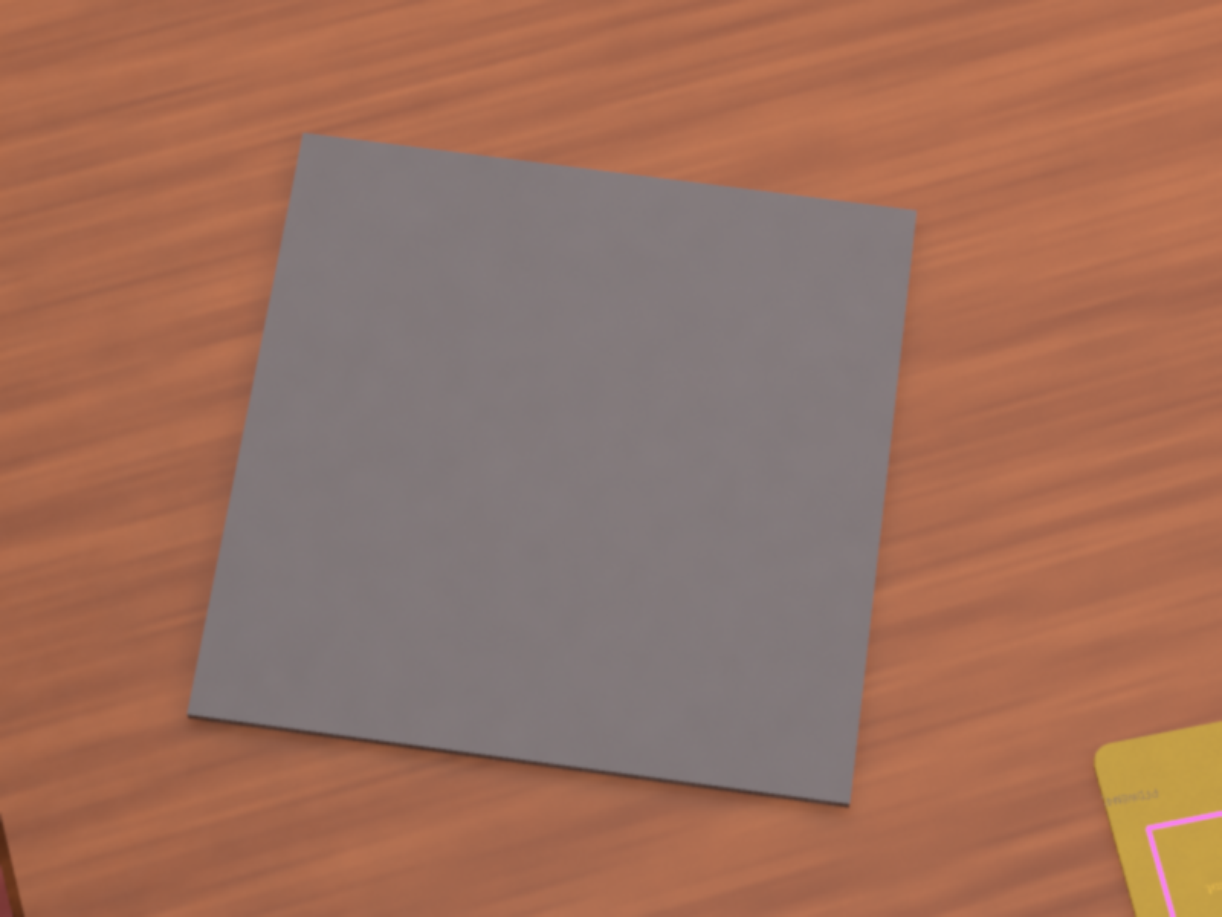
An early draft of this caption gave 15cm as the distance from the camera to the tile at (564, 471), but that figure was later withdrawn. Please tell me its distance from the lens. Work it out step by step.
Physical size ≈ 10.4 cm
Edge pixels: (245, 424), (881, 508)
Size in pixels = √((881 - 245)² + (508 - 424)²) = 642 px
Focal length ≈ 3190 px
Depth = focal length · physical size / size in pixels = 3190 · 10.4 / 642 = 51.7 cm
